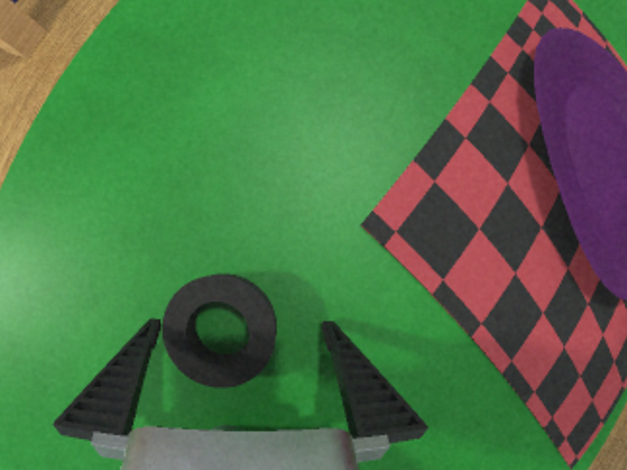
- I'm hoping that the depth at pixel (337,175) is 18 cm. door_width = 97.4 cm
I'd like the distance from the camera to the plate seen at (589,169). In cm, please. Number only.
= 19.1
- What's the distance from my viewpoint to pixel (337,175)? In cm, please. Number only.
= 17.8
